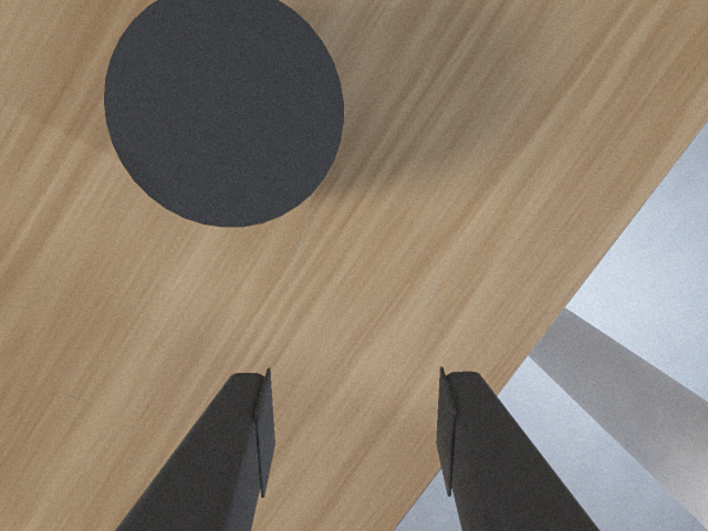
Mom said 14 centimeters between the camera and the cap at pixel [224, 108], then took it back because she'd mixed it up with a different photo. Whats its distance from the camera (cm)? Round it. The depth is 13 centimeters.
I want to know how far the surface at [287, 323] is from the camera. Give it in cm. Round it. 18 centimeters or so.
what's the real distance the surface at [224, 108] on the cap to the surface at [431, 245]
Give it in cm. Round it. Around 8 centimeters.
